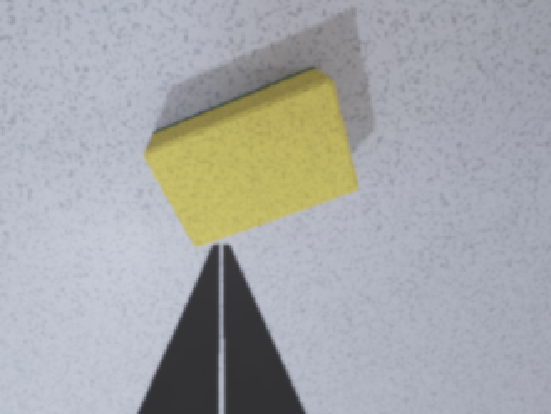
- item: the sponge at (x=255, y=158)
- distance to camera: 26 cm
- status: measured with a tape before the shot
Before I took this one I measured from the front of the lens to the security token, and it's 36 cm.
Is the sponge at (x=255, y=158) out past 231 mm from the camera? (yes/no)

yes

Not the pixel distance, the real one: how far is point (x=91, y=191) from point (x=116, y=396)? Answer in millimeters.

Straight line: 281 mm.

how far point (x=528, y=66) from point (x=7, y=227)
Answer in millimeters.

I get 441 mm.

